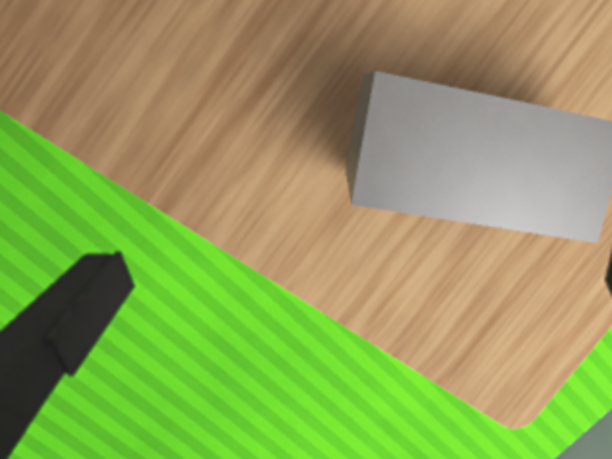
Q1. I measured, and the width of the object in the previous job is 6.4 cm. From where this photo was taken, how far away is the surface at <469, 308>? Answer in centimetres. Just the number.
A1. 28.8

